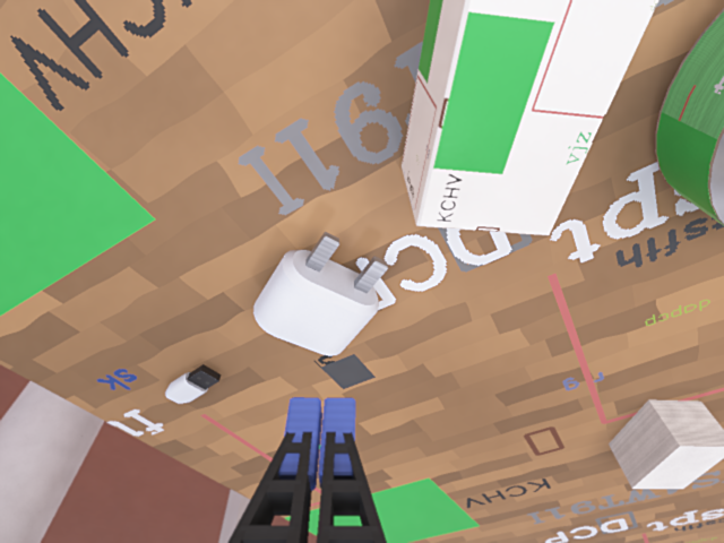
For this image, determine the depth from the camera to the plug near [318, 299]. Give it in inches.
5.9 in
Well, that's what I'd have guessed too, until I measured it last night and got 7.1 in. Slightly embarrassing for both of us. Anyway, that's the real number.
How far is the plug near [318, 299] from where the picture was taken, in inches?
7.1 in
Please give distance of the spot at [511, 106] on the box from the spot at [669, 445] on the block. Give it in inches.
11.3 in
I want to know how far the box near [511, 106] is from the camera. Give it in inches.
4.3 in
